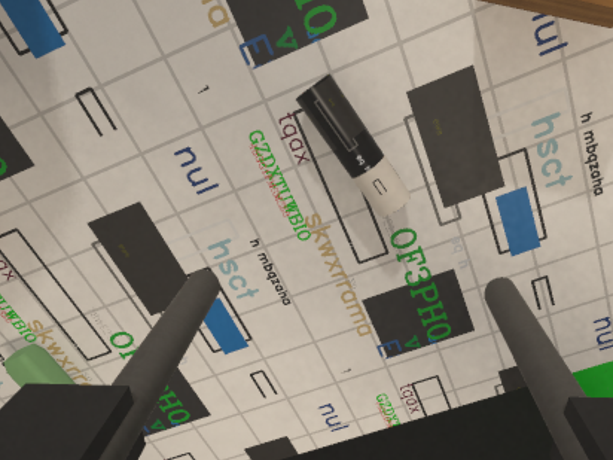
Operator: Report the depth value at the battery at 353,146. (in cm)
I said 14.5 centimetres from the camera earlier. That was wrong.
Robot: 16.9 centimetres
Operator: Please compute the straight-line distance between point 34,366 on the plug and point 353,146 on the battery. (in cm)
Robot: 21.3 centimetres
